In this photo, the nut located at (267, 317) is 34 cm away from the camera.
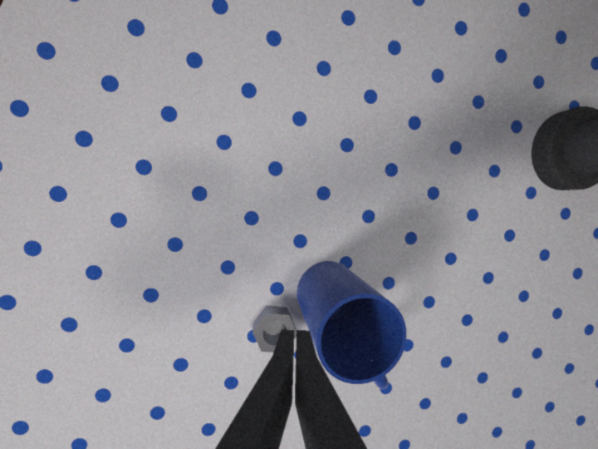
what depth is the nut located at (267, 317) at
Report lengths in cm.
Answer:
34 cm
